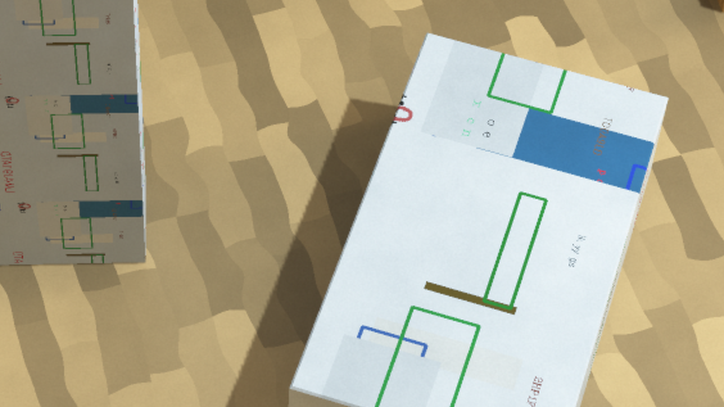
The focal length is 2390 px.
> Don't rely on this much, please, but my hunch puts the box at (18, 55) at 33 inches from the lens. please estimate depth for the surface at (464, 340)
Roughly 32.4 inches
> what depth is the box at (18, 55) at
Roughly 31 inches
